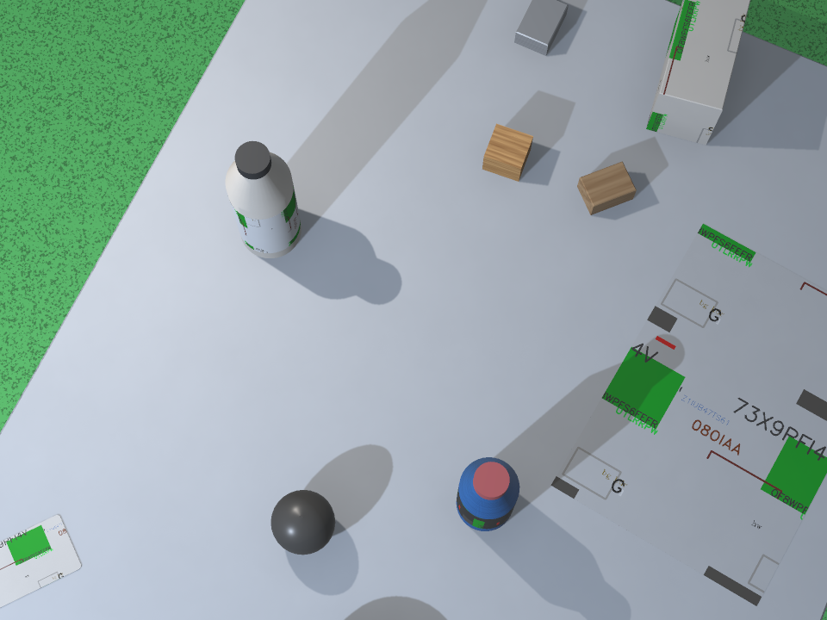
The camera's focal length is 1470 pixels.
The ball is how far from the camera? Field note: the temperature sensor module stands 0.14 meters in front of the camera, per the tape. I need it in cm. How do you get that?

True size ~ 5.5 cm
Opposite edges: (270, 522), (334, 522)
Apparent size = 334 - 270 = 64 px
Depth = focal length * true size / apparent size = 1470 * 5.5 / 64 = 126.3 cm
